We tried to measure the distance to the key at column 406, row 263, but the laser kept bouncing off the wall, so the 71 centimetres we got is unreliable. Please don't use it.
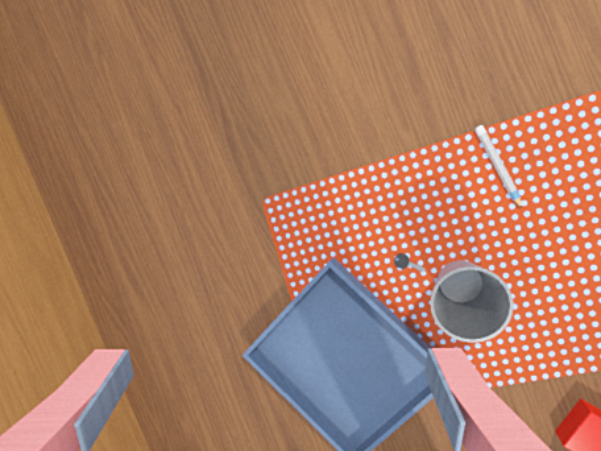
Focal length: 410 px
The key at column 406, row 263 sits 50 centimetres from the camera.
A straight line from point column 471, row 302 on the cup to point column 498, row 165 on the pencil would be 16 centimetres long.
